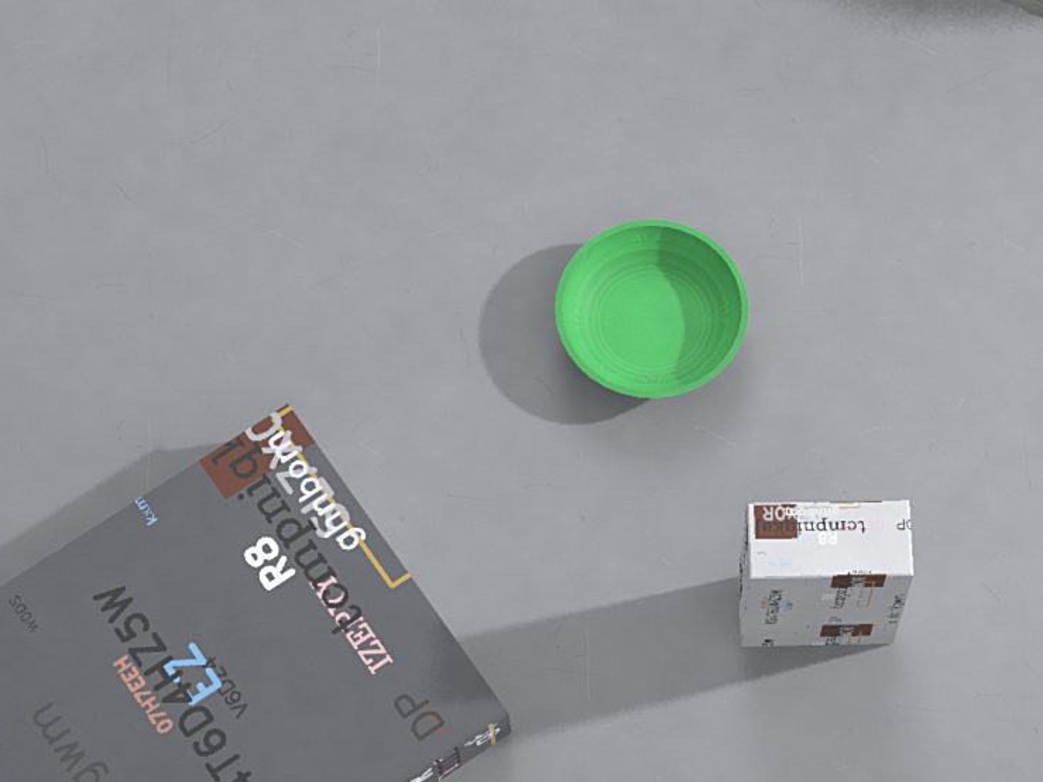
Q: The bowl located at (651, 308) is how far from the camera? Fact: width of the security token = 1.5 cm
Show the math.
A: Real size ≈ 8.4 cm
Edges: (586, 243), (717, 373)
Size in the image = sqrt((717 - 586)^2 + (373 - 243)^2) = 185 px
Focal length ≈ 3040 px
Depth = focal length * real size / size in the image = 3040 * 8.4 / 185 = 138.0 cm
